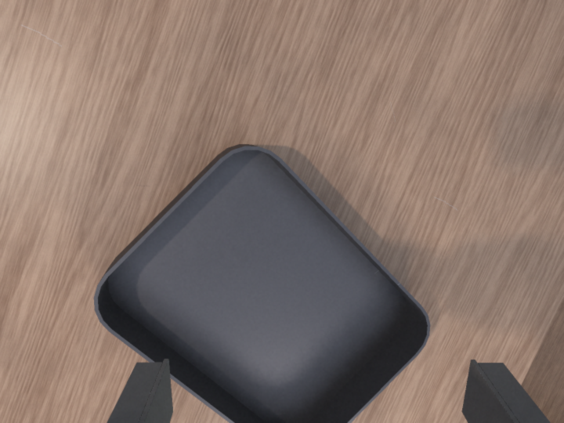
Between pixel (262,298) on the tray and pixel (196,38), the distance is 18.1 cm.
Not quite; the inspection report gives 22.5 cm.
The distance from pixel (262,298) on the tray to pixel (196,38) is 22.5 cm.
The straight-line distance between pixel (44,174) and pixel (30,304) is 10.8 cm.
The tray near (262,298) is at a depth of 37.8 cm.
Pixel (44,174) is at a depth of 32.6 cm.
